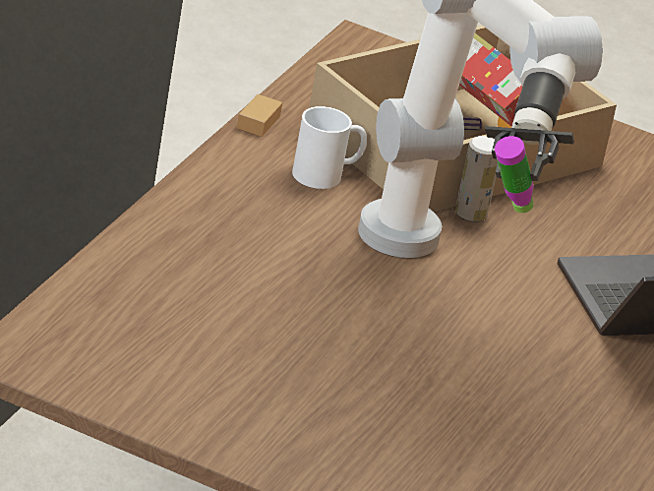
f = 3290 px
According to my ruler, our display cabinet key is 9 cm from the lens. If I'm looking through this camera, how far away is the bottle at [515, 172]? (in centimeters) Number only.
473
